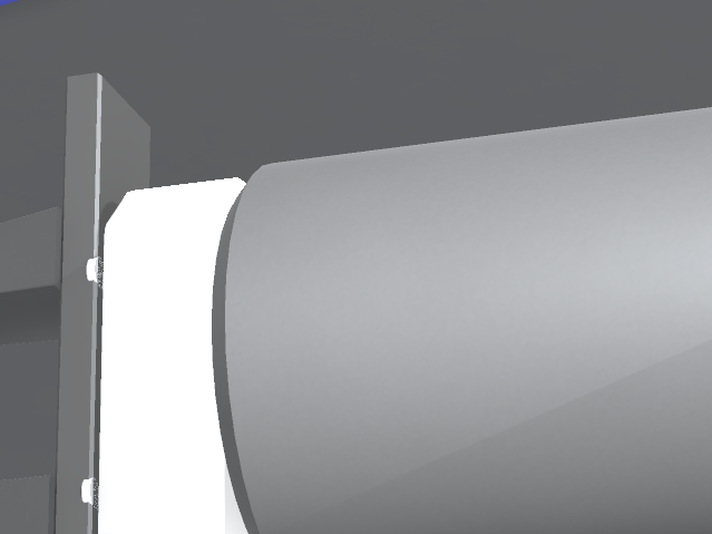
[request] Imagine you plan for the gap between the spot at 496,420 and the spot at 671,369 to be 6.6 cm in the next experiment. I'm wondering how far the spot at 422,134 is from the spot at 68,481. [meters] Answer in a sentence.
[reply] In the real scene, the spot at 68,481 and the spot at 422,134 are separated by 2.117m, point to point.
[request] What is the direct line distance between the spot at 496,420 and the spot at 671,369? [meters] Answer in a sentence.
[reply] A straight line from the spot at 496,420 to the spot at 671,369 would be 0.024m long.
